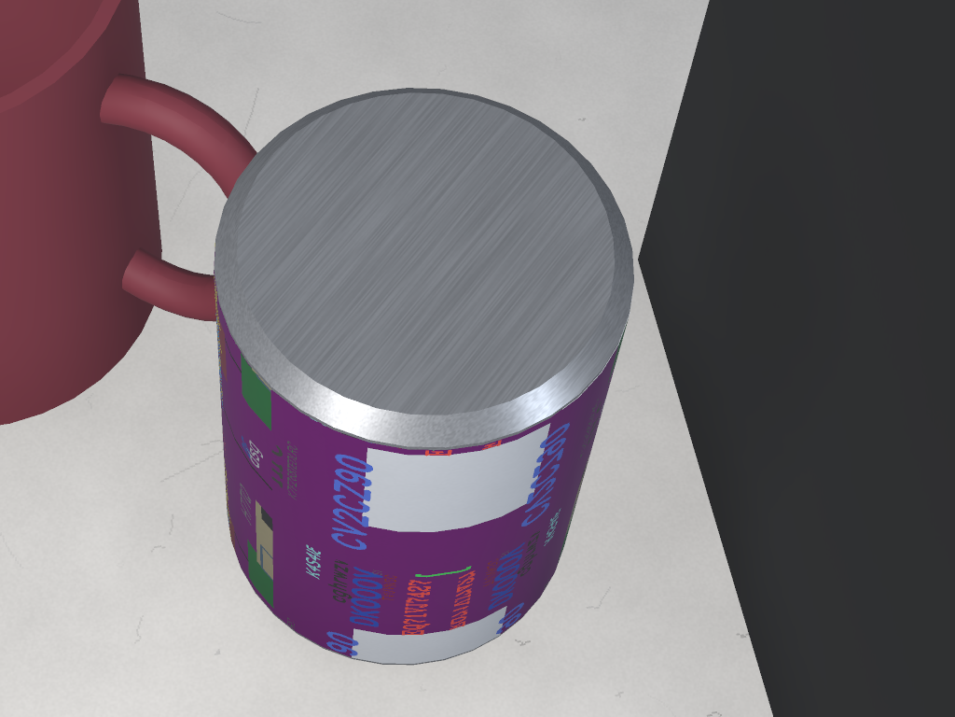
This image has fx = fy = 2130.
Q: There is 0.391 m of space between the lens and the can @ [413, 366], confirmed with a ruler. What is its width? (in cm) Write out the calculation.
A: Distance ≈ 39.1 cm (your figure)
Edges: (221, 386), (614, 364)
Span in pixels = √((614 - 221)² + (386 - 364)²) = 394 px
Actual span = distance × span in pixels / focal length = 39.1 × 394 / 2130 = 7.2 cm
